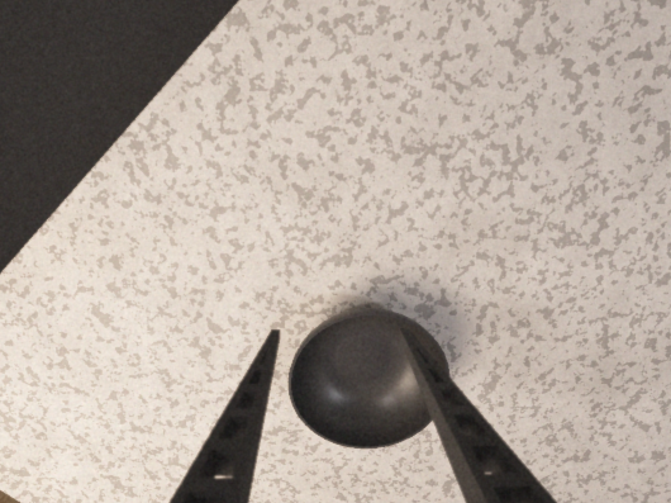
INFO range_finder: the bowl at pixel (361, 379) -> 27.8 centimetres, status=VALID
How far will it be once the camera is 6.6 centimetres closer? 21.2 centimetres
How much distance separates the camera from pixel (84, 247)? 23.1 centimetres
